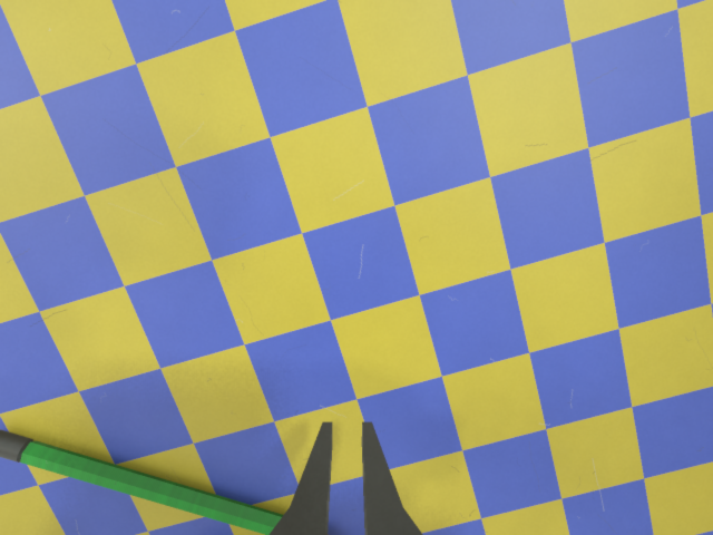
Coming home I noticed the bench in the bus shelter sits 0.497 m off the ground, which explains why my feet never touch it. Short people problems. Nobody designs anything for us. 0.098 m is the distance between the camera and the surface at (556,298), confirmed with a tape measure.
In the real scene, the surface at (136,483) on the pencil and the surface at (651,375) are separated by 0.122 m, point to point.
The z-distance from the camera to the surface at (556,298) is 0.098 m.
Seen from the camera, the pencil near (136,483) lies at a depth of 0.104 m.
